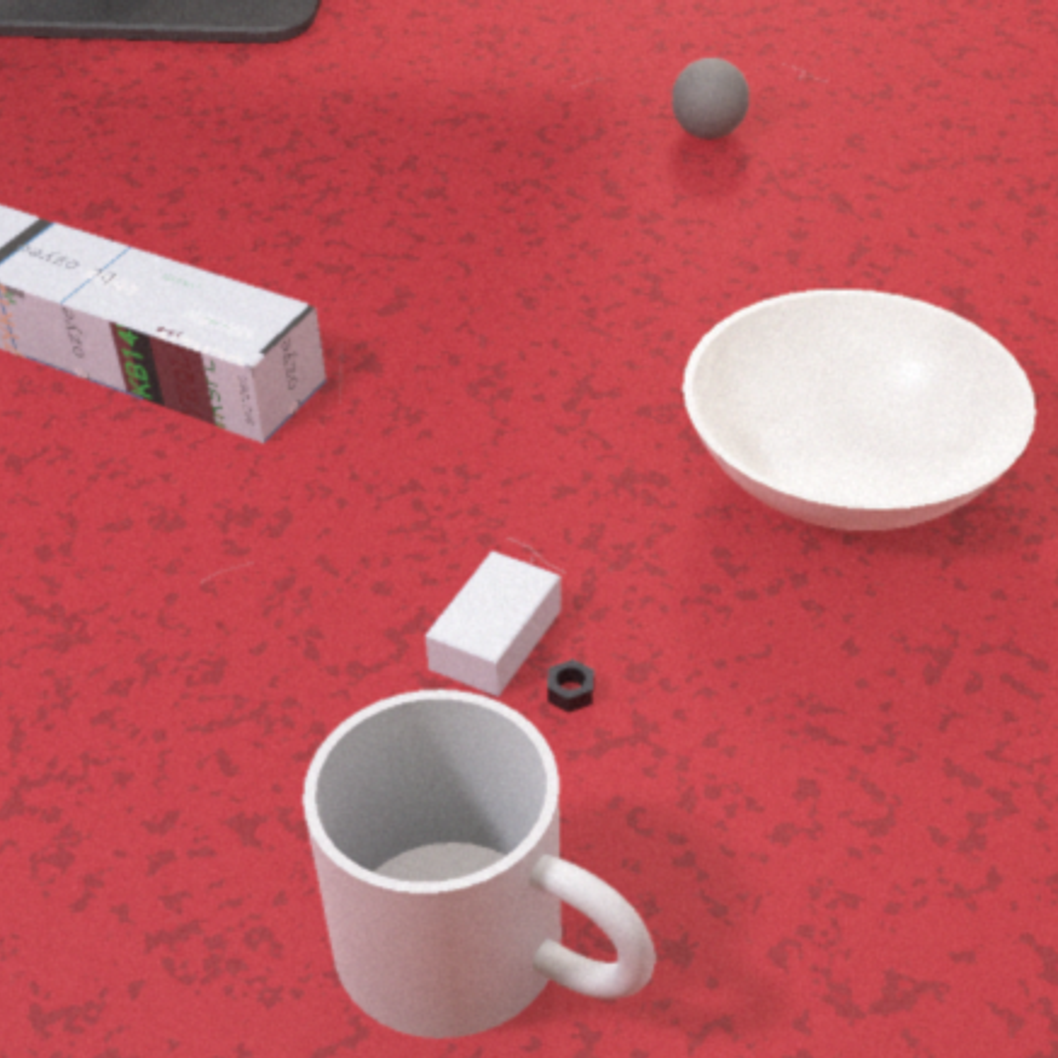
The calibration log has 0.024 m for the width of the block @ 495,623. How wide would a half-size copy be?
0.012 m

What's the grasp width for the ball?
0.029 m

